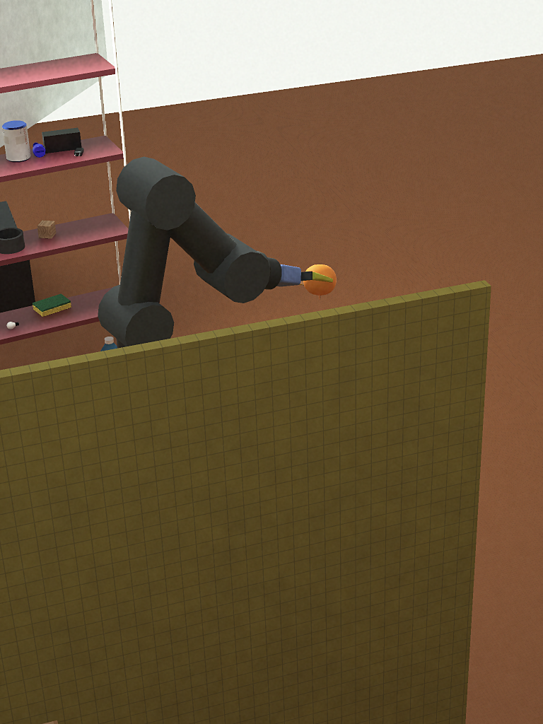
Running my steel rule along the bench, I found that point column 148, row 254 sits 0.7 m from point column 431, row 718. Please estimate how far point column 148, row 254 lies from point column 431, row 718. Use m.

0.7 m

